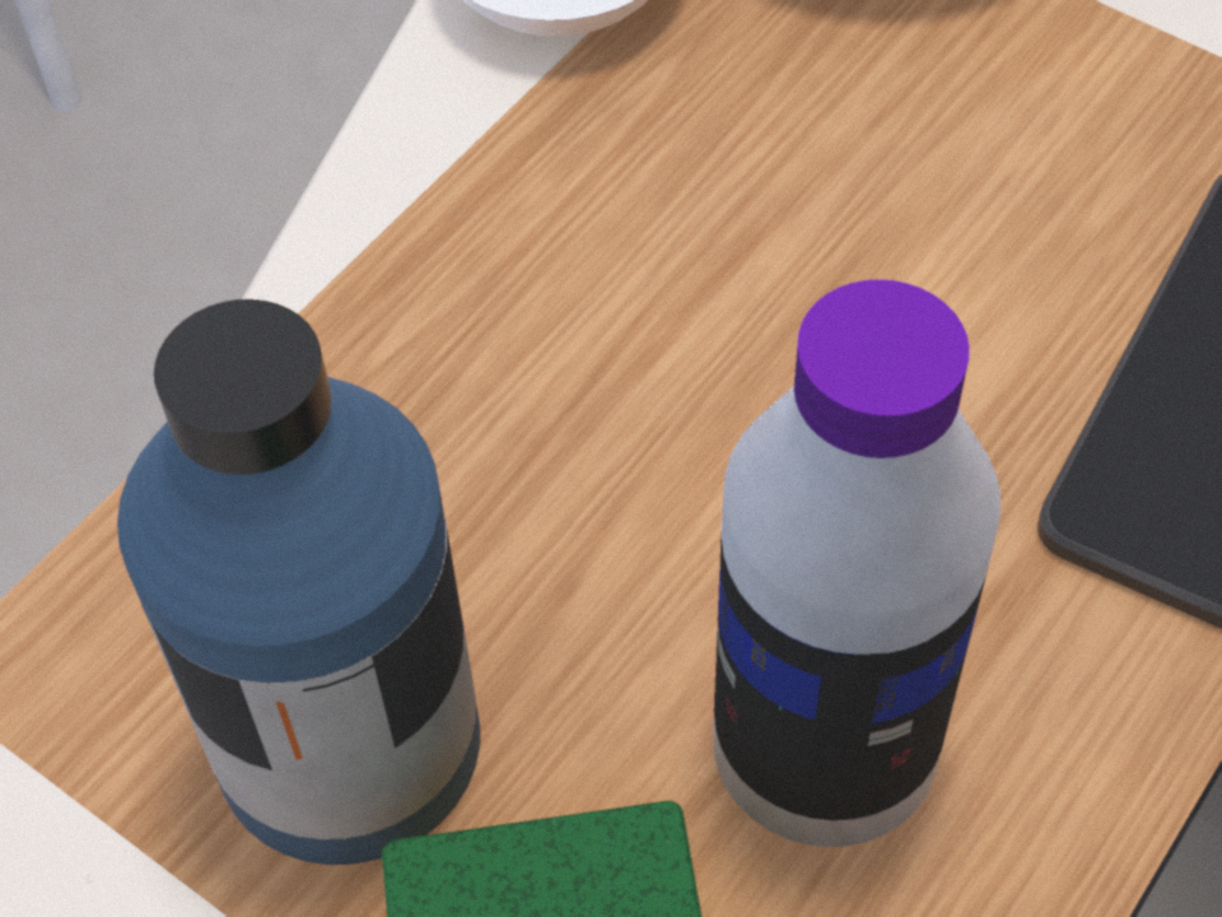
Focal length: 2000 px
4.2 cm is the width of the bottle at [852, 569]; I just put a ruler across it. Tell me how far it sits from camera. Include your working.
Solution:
True size: about 4.2 cm, as given
Endpoints: (721, 555), (986, 570)
Size in pixels = sqrt((986 - 721)^2 + (570 - 555)^2) = 265 px
Depth = focal length * true size / size in pixels = 2000 * 4.2 / 265 = 31.7 cm
